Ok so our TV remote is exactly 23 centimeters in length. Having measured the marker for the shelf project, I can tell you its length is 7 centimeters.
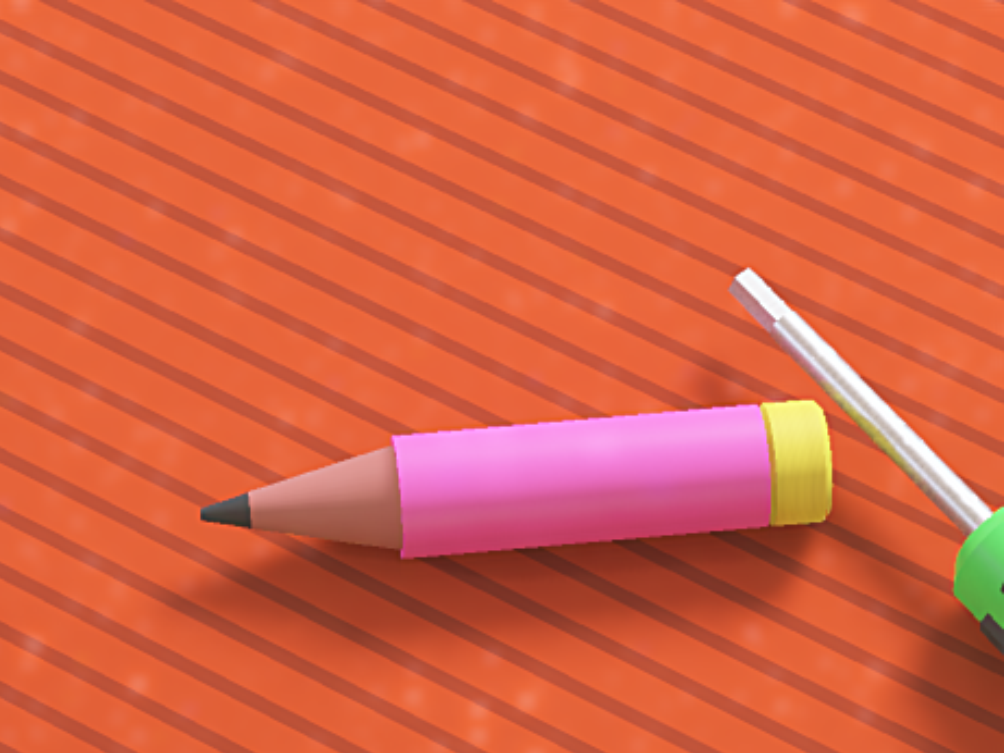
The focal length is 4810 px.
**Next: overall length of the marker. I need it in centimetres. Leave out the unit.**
7

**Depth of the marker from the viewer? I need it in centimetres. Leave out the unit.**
53.1

